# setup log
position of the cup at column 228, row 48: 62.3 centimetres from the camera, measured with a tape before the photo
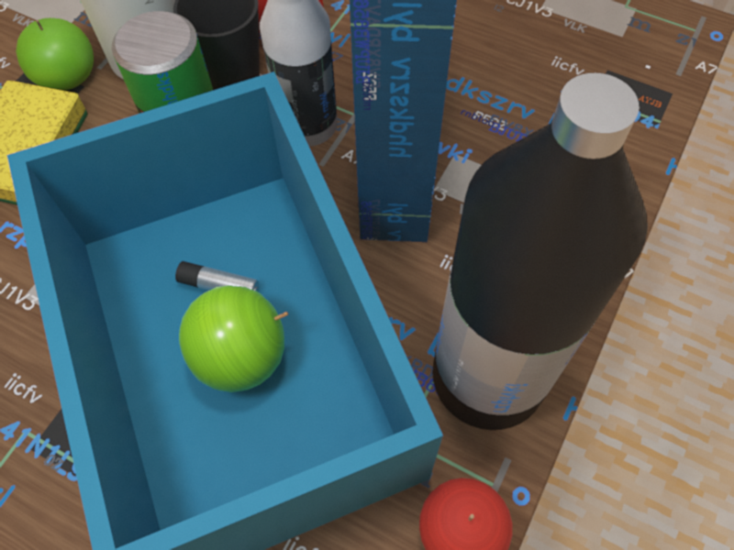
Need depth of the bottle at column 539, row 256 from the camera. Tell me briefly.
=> Depth: 31.9 centimetres.
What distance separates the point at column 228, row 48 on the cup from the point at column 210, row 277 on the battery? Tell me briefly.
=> 20.5 centimetres
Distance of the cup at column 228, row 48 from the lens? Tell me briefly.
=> 62.3 centimetres, going by the figure you gave.
